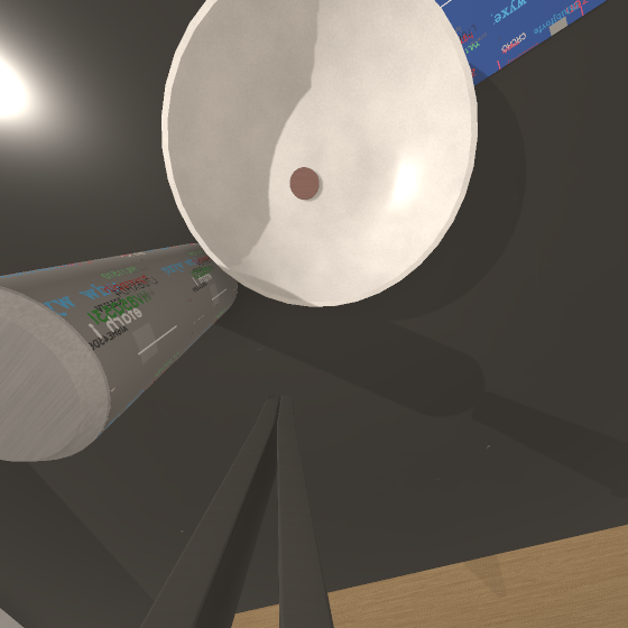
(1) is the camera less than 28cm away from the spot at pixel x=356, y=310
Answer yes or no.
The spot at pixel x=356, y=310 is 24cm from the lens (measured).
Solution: yes
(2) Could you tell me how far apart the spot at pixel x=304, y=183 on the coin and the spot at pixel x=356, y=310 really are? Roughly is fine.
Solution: Straight line: 11cm.
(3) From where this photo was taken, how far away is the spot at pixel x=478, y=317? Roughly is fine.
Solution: 24cm from the camera.
